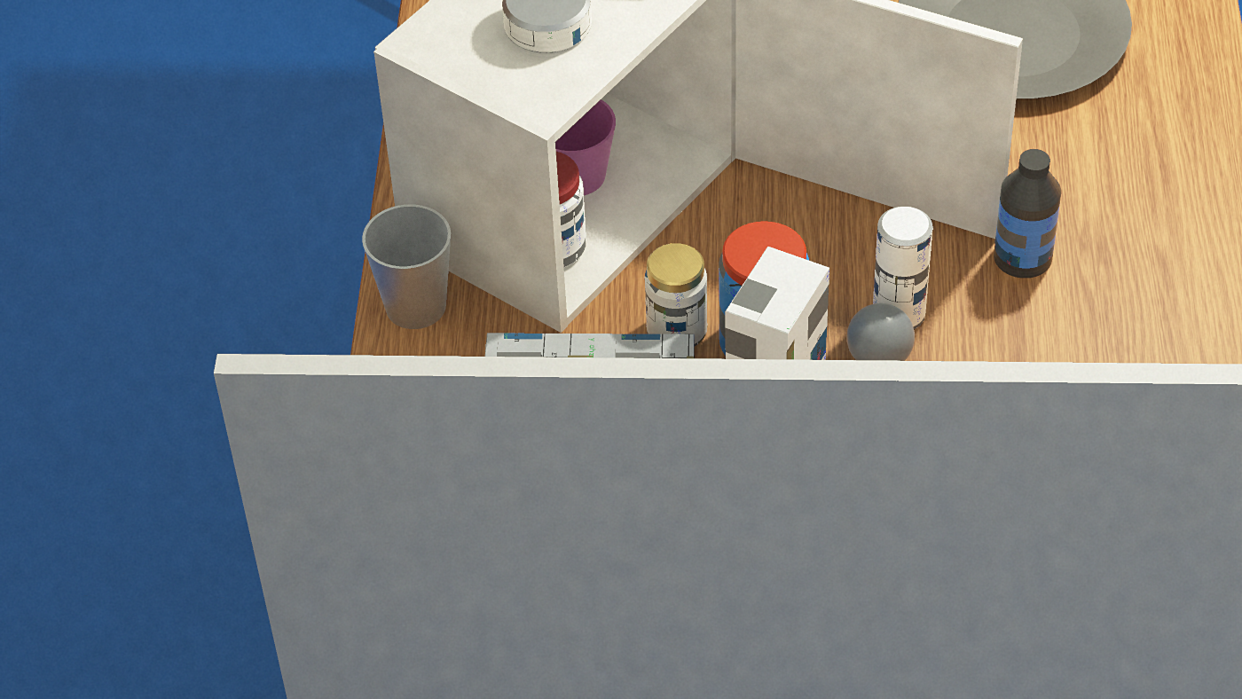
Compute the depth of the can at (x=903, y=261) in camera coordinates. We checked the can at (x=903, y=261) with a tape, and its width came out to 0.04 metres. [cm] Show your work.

Actual span = 4.0 cm (given)
Edge pixels: (875, 265), (928, 269)
Apparent span = sqrt((928 - 875)**2 + (269 - 265)**2) = 53 px
Focal length ~ 2640 px
Depth = focal length * actual span / apparent span = 2640 * 4.0 / 53 = 199.2 cm
